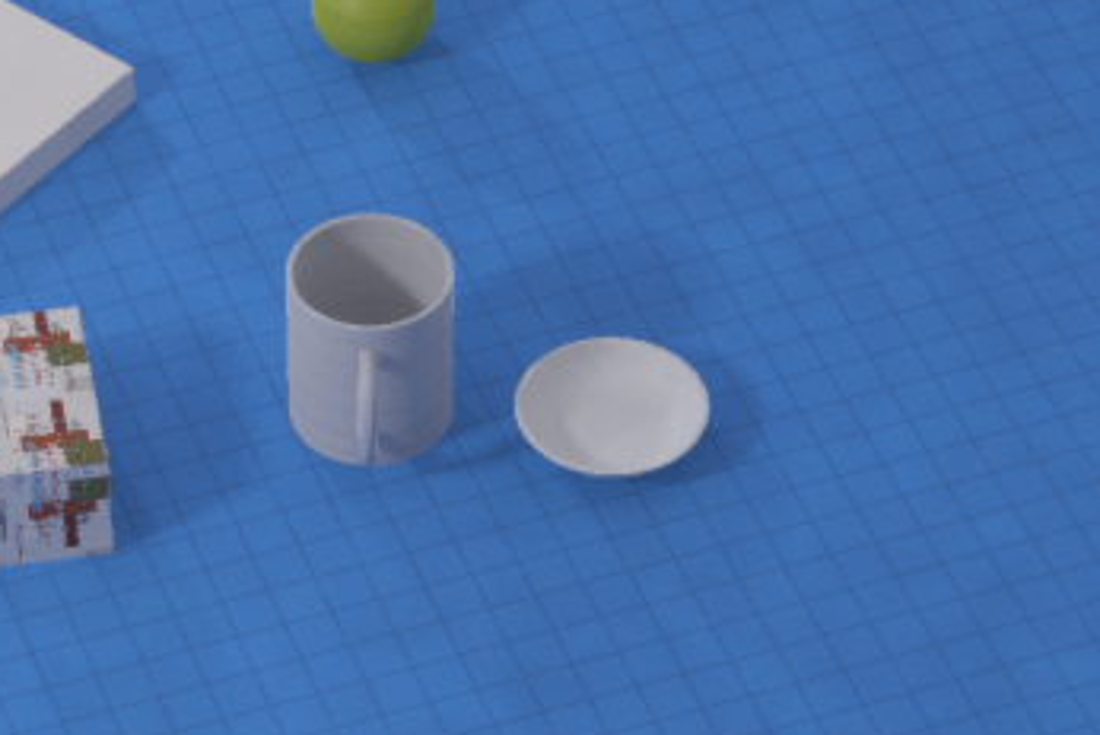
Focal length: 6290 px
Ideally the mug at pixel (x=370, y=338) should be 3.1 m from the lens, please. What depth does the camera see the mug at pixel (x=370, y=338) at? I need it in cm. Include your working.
True span: about 8.9 cm
Edges: (287, 338), (453, 338)
Apparent span = 453 - 287 = 166 px
Distance from the camera = focal length * true span / apparent span = 6290 * 8.9 / 166 = 337.2 cm
